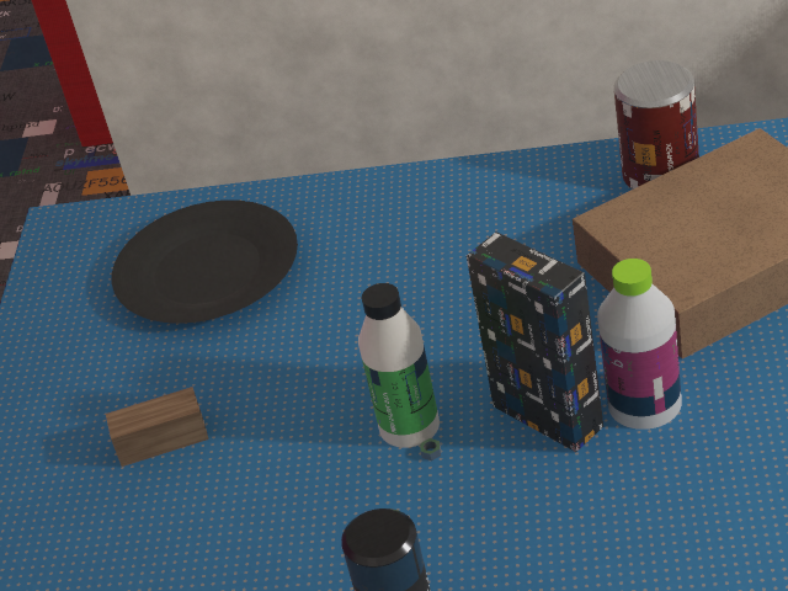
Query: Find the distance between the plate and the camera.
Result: It's 168 centimeters away.
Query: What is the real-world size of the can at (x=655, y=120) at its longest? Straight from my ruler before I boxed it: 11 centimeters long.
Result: 11 centimeters end to end.
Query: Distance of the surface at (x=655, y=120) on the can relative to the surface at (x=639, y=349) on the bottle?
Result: 31 centimeters
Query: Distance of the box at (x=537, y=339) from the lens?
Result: Depth: 139 centimeters.
